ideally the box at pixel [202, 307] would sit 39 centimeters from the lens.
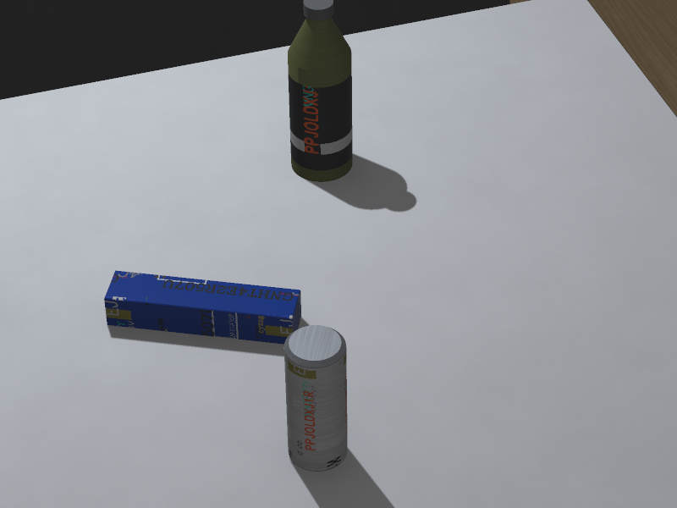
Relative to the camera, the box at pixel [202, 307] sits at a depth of 186 centimeters.
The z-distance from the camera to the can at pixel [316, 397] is 168 centimeters.
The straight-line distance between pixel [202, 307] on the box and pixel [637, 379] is 41 centimeters.
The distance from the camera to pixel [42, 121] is 215 centimeters.
